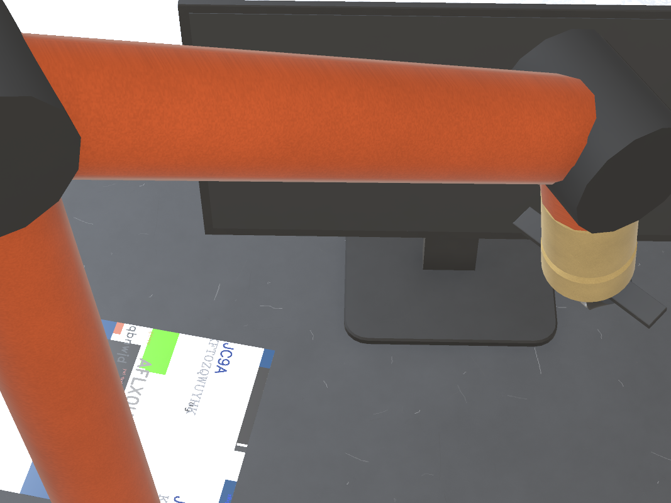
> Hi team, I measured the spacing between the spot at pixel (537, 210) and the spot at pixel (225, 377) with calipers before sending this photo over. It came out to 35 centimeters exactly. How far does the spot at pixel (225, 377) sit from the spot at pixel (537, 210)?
I get 35 centimeters.
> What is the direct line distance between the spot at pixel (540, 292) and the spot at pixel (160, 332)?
39 centimeters
